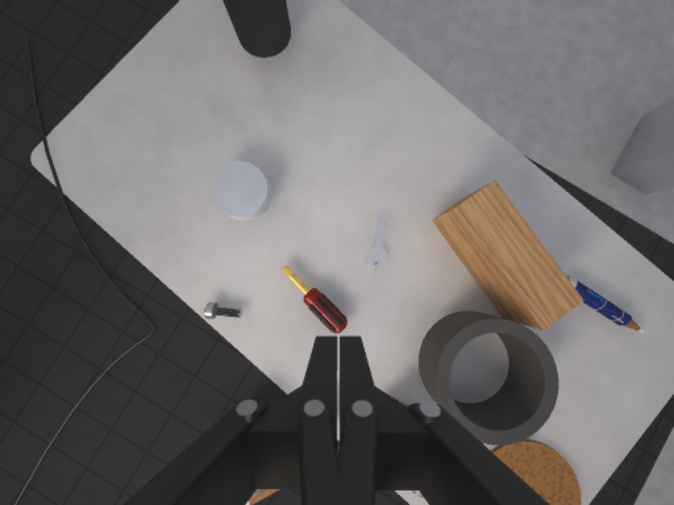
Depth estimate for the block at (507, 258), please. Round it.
23 centimetres.

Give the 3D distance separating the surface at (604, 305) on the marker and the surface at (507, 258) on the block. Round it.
13 centimetres or so.

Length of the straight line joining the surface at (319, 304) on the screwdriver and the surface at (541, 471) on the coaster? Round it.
Approximately 26 centimetres.

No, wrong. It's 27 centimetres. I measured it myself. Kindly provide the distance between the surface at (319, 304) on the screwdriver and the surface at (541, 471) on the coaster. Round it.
That's given as 27 centimetres.

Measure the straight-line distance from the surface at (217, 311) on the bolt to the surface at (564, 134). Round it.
It comes to 152 centimetres.

